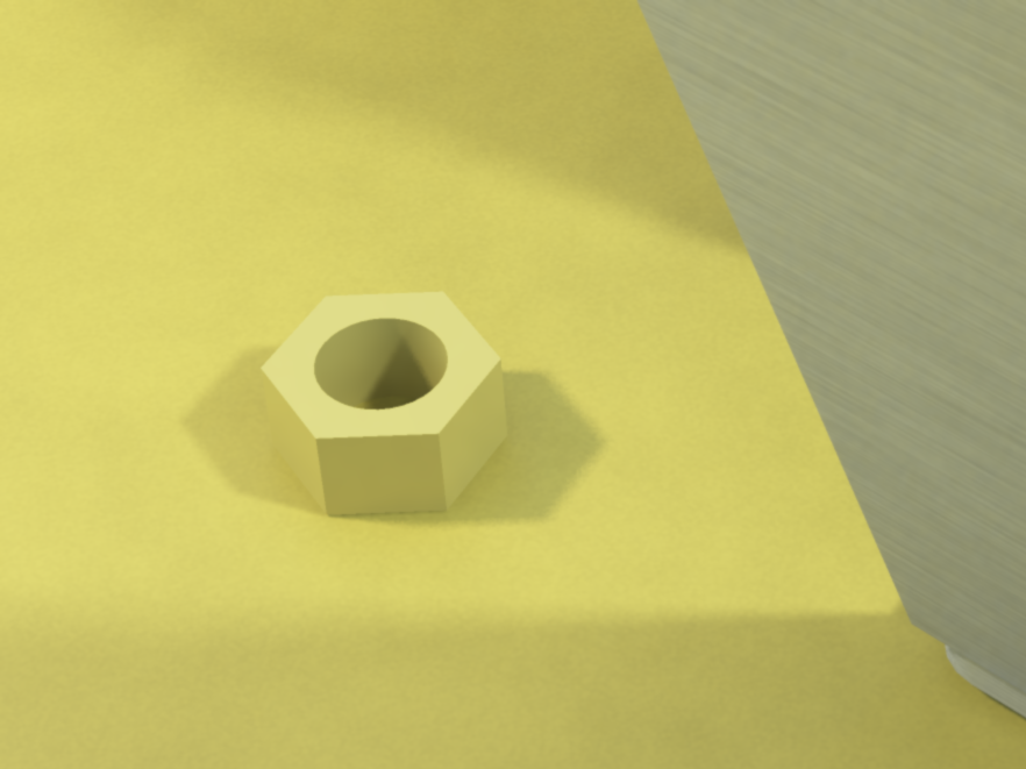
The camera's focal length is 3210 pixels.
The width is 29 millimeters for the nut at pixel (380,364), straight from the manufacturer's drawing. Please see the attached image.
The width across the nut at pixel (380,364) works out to 29 millimeters.
